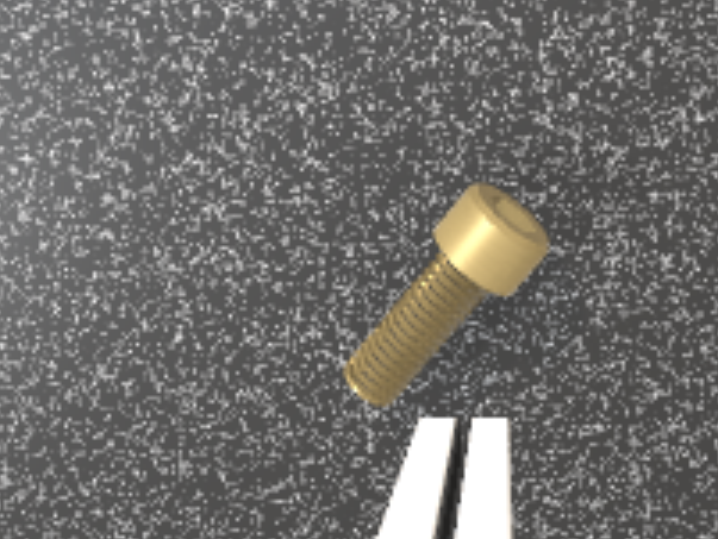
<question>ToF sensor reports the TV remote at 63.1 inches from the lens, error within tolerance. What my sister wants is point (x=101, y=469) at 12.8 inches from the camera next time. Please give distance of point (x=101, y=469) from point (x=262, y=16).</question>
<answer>5.4 inches</answer>
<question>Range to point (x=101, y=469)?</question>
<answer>11.2 inches</answer>
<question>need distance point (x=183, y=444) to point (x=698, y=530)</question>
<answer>5.7 inches</answer>
